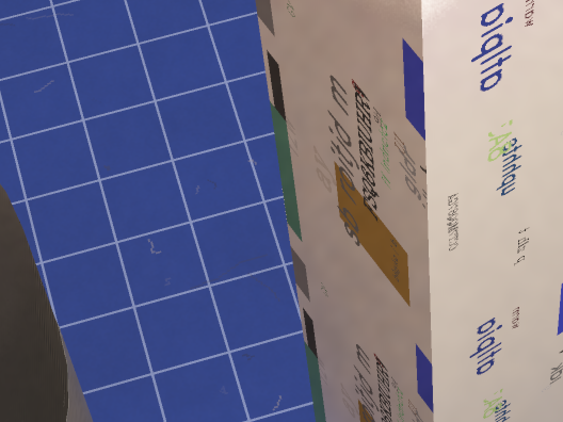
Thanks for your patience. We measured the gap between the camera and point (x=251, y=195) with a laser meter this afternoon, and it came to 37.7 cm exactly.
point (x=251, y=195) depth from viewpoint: 37.7 cm.
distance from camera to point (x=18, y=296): 21.3 cm.
